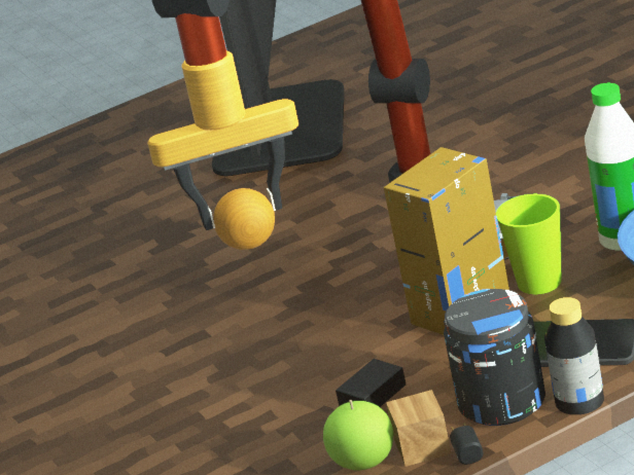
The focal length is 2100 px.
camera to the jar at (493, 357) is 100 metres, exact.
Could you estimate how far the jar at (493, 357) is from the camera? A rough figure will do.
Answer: I think there's been a mix-up: it looks like 2.1 metres, not 100 metres.
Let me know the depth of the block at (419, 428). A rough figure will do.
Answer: Approximately 2.1 metres.
